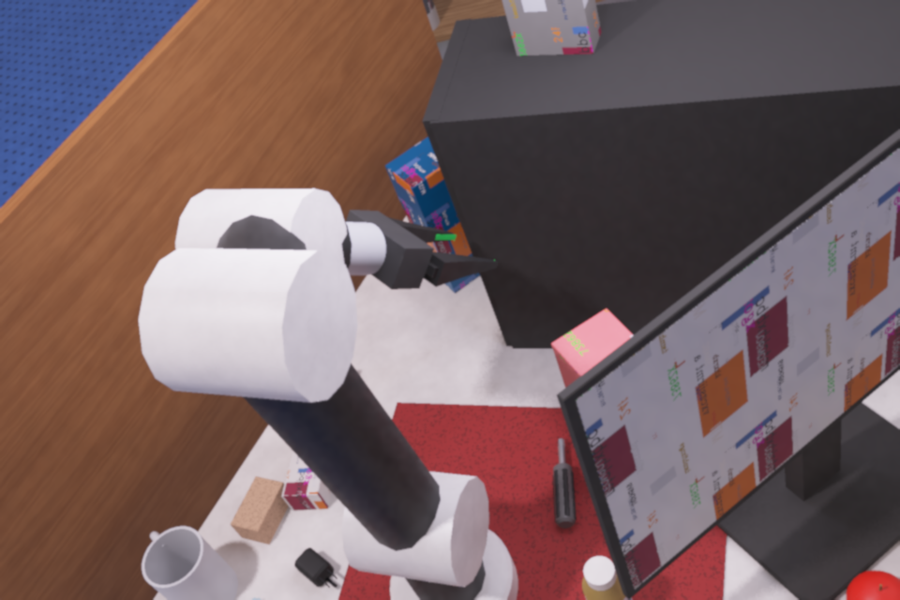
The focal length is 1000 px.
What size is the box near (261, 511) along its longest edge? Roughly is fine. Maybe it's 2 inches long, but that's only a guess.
3 inches
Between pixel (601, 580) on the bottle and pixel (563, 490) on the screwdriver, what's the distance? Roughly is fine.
7 inches
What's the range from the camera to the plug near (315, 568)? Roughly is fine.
46 inches
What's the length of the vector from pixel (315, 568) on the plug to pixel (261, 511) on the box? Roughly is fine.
4 inches
